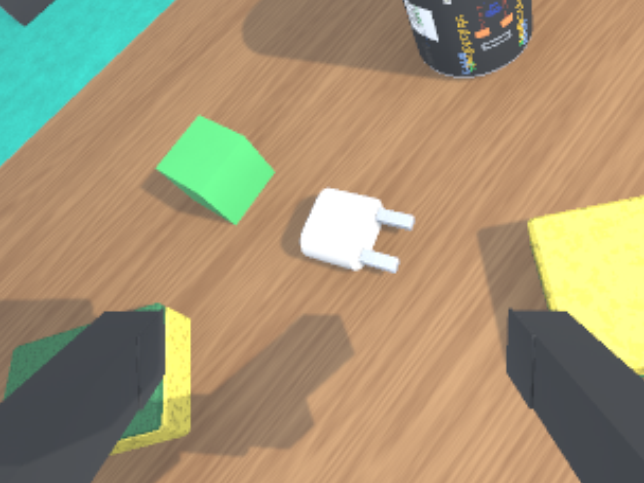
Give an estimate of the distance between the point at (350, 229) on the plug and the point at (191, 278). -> Close to 10.1 centimetres.
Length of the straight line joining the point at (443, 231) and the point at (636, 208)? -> About 8.4 centimetres.
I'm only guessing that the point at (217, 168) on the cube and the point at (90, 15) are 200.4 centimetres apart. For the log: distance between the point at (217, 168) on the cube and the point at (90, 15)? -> Somewhere around 191.5 centimetres.
